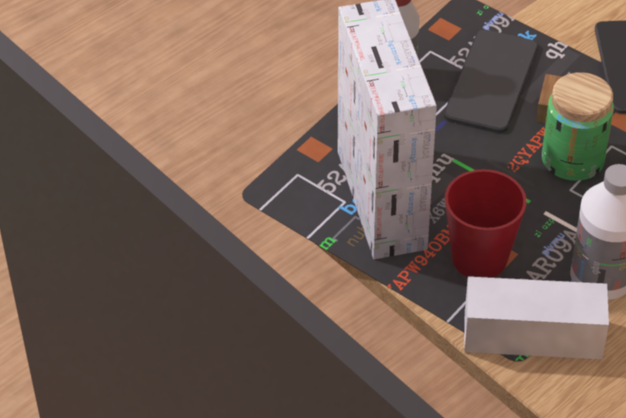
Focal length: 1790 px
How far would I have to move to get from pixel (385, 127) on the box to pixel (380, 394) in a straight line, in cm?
About 54 cm.
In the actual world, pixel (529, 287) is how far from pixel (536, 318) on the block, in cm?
That's roughly 4 cm.
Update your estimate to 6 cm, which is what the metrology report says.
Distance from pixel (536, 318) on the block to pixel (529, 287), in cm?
It comes to 6 cm.
